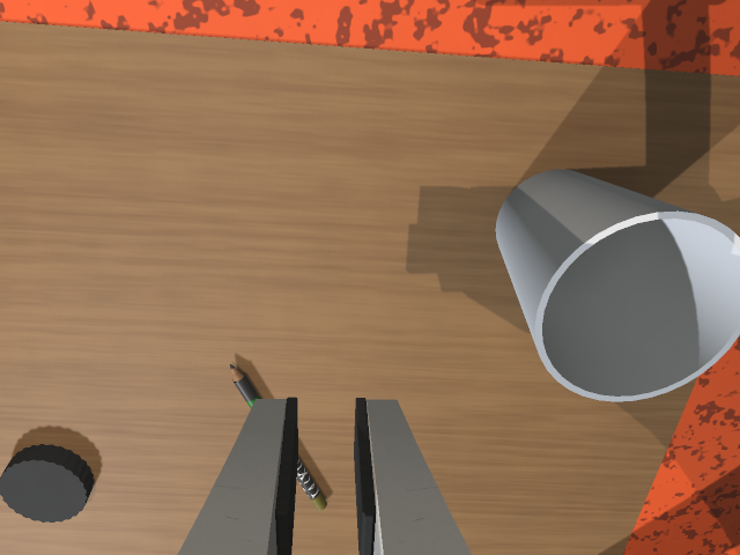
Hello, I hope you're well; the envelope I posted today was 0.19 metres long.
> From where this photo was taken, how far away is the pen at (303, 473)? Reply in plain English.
Close to 0.405 metres.
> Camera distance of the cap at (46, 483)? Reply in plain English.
The camera is 0.38 metres from the cap at (46, 483).
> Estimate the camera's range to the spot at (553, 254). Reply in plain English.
0.249 metres from the camera.
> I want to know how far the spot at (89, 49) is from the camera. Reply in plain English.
It's roughly 0.28 metres from the lens.
